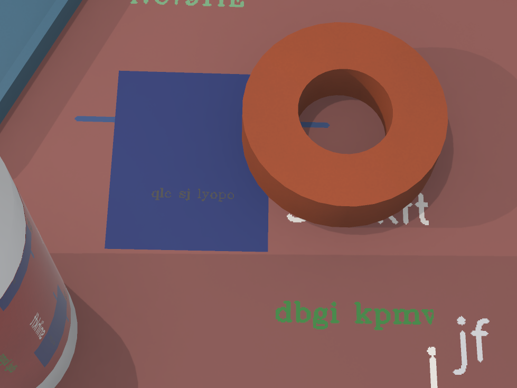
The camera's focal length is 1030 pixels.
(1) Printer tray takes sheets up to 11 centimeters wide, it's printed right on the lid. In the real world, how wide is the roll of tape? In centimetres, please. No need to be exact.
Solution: 7 centimeters
